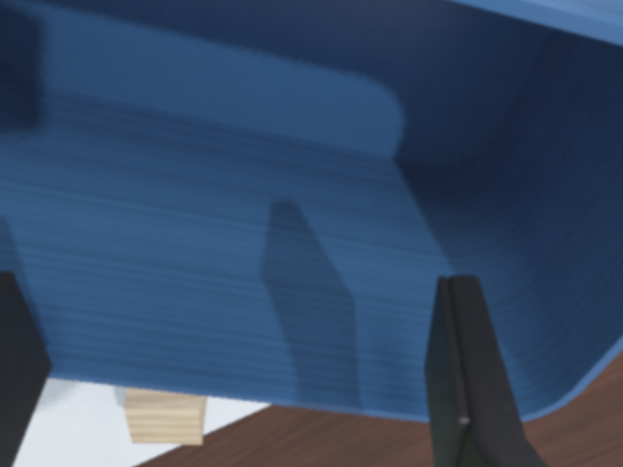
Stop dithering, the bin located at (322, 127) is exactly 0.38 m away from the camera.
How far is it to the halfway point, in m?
0.19
